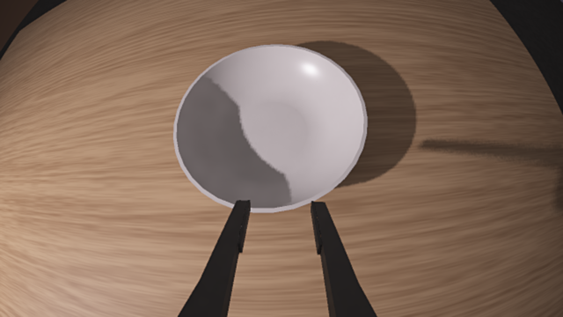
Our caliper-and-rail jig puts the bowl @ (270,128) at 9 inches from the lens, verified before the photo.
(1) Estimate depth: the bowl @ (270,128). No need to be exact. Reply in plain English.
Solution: That's 9 inches.
